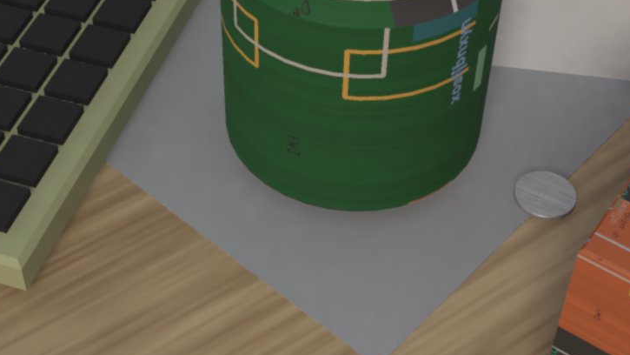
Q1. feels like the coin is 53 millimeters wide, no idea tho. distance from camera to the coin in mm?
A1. 378 millimeters

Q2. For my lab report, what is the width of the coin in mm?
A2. 19 millimeters

